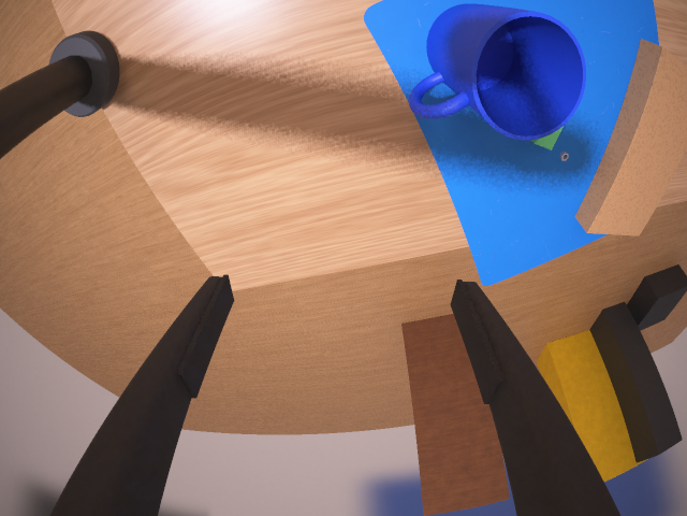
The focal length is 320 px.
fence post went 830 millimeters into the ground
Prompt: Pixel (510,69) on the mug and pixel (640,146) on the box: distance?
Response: Roughly 192 millimeters.

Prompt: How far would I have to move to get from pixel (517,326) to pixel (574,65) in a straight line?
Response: Roughly 2406 millimeters.

